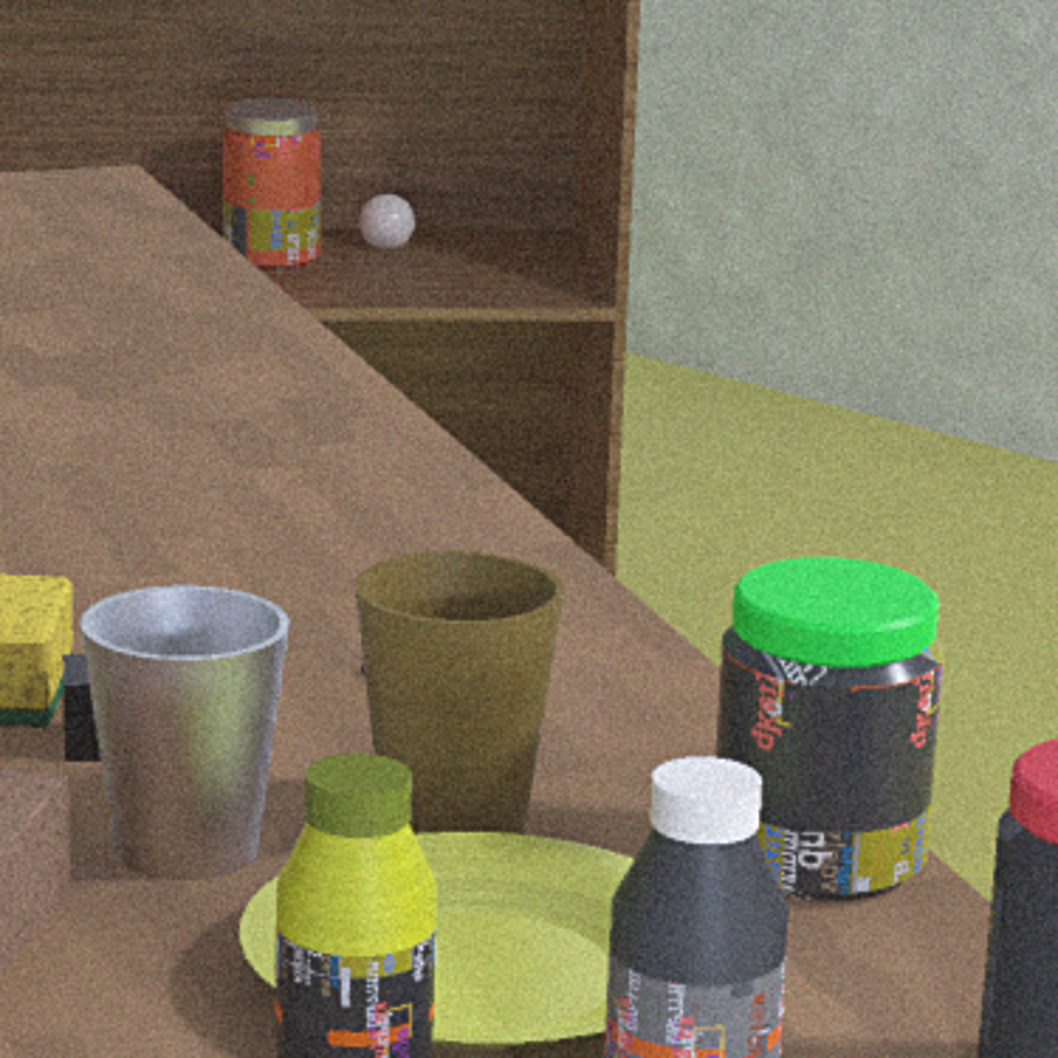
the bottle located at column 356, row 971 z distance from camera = 1.055 meters.
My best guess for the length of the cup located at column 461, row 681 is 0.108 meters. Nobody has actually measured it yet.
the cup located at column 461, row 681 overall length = 0.101 meters.
